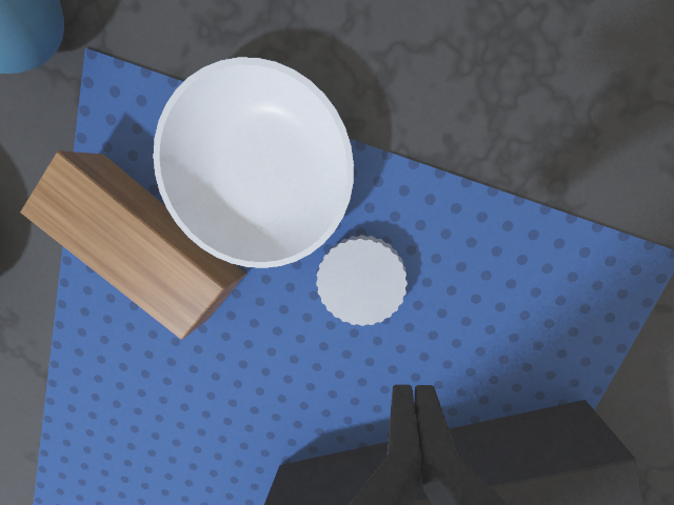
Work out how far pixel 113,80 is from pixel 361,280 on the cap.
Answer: approximately 16.6 centimetres
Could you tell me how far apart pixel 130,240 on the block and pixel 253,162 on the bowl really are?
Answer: approximately 7.1 centimetres
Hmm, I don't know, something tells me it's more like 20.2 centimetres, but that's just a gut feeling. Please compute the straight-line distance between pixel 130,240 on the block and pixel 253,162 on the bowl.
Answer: approximately 7.1 centimetres
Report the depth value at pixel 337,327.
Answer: approximately 20 centimetres
